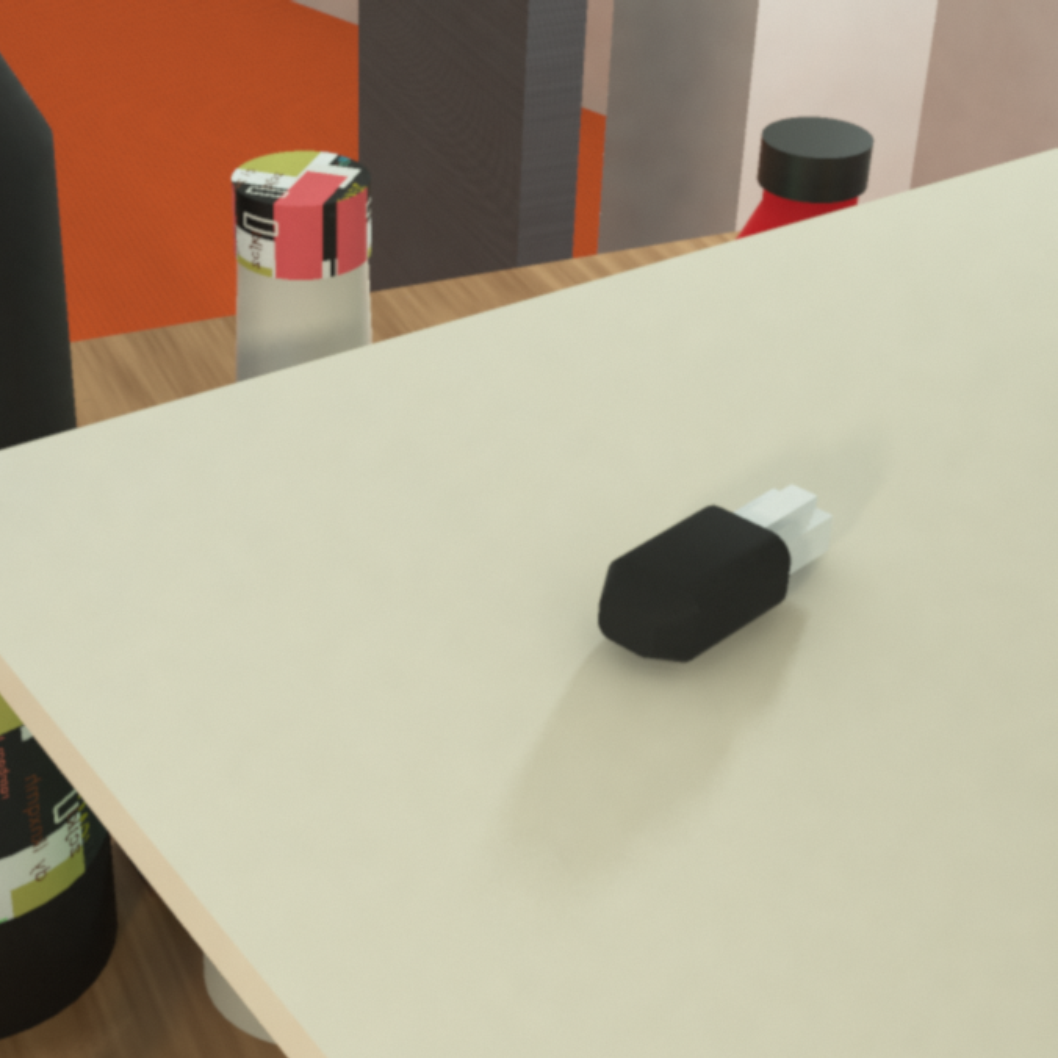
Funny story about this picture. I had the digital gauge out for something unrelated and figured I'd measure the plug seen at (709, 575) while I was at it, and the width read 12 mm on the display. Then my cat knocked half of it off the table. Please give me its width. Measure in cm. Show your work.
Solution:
True size = 1.2 cm (given)
Answer: 1.2 cm
